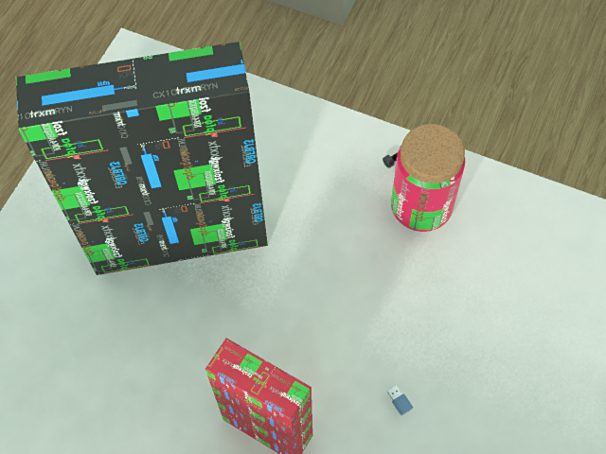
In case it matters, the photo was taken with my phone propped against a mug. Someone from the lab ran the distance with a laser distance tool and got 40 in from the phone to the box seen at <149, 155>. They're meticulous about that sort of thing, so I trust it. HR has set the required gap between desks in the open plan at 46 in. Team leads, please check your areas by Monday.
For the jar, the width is 3 in.
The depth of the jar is 45 in.
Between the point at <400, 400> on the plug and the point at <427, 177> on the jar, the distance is 11 in.
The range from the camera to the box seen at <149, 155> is 40 in.
